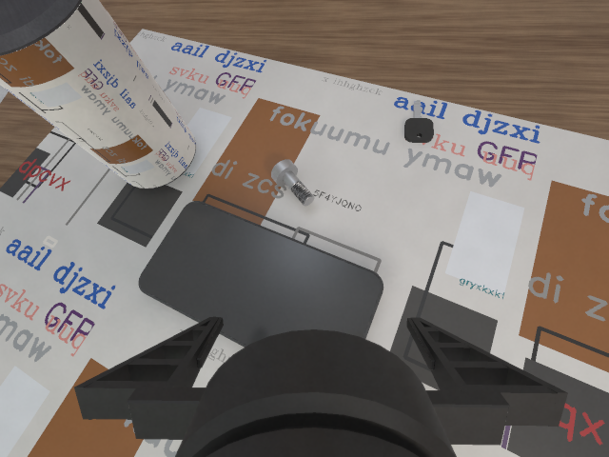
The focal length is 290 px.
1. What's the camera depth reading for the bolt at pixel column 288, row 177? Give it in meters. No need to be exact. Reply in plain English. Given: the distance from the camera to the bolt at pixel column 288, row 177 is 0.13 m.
According to the information above, 0.13 m.
